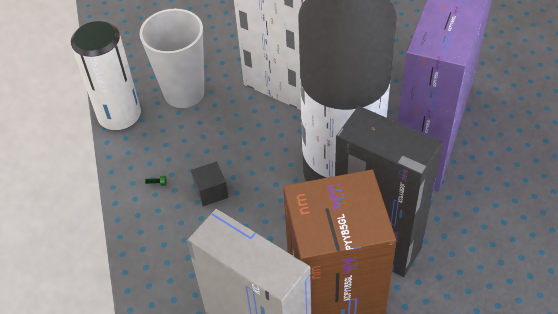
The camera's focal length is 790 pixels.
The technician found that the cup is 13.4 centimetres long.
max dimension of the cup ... 13.4 centimetres.
